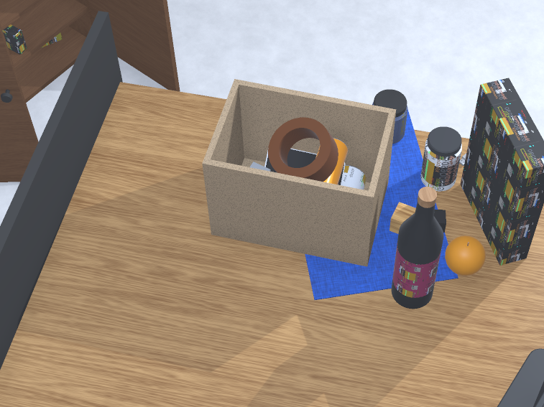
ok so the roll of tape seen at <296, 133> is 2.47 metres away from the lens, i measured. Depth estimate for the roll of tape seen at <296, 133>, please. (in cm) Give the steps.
Distance from the camera ≈ 247.0 cm (from the question)
Answer: 247.0 cm
